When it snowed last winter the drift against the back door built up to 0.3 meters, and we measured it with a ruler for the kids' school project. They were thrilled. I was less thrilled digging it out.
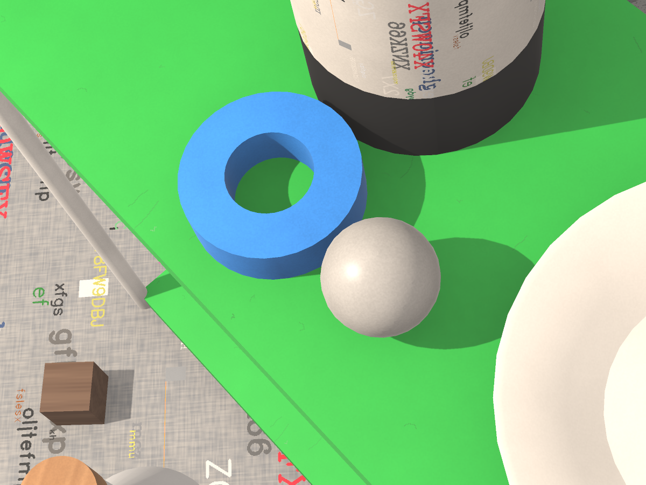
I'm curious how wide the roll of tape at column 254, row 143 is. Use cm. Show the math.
Distance ≈ 40.5 cm
Endpoints: (182, 208), (362, 163)
Apparent span = √((362 - 182)² + (208 - 163)²) = 186 px
Focal length ≈ 1160 px
Actual span = distance · apparent span / focal length = 40.5 · 186 / 1160 = 6.5 cm
